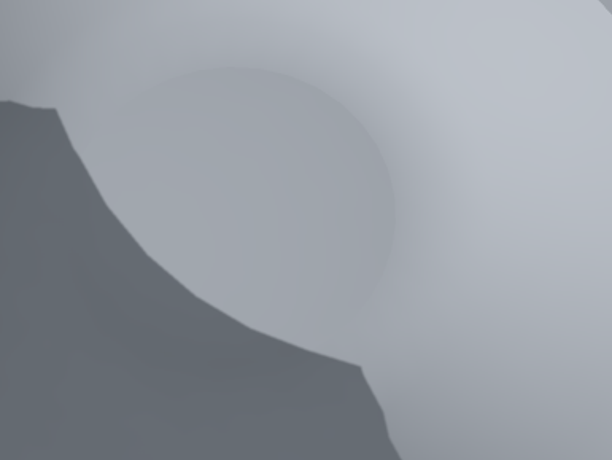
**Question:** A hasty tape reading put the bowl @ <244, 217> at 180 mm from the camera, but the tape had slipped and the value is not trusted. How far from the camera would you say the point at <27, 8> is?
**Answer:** 173 mm

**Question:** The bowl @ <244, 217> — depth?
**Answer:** 209 mm

